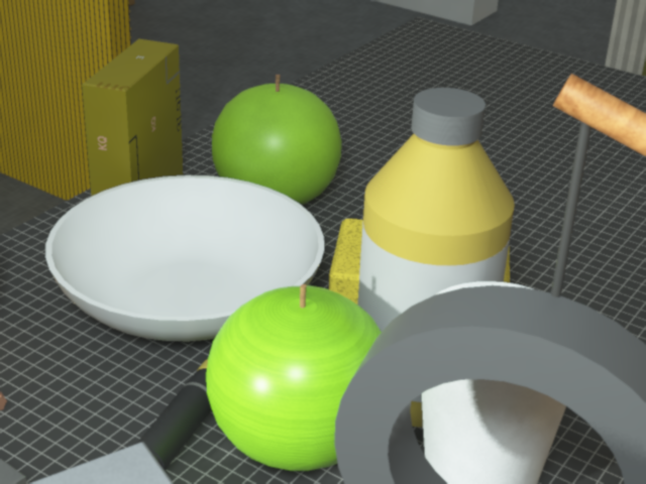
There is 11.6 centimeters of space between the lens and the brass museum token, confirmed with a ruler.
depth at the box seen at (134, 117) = 61.9 centimeters
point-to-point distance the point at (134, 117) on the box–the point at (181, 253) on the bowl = 8.2 centimeters
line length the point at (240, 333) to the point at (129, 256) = 17.7 centimeters
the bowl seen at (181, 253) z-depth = 62.3 centimeters
